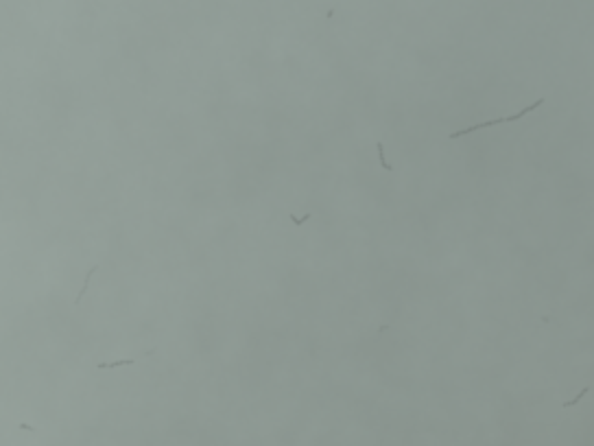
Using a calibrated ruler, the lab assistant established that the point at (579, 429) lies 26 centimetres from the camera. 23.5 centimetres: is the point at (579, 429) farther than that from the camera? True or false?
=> true
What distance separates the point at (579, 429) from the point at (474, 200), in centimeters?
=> 6.5
